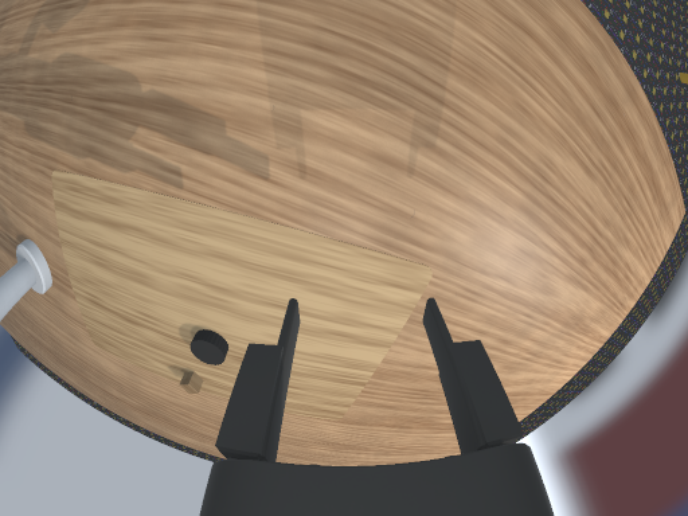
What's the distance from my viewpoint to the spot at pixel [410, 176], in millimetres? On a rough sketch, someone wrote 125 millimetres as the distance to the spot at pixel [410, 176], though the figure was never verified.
It's roughly 198 millimetres from the lens.

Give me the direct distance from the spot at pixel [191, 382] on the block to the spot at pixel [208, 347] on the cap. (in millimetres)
Close to 99 millimetres.

